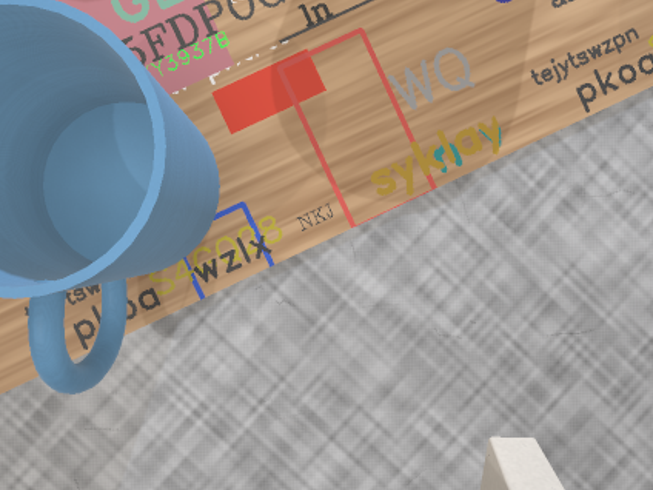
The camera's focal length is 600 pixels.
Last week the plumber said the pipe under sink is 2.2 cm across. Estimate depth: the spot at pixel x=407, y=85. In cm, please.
27.5 centimeters.
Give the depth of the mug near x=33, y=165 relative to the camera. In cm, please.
25.1 centimeters.
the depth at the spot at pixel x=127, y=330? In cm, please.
26.8 centimeters.
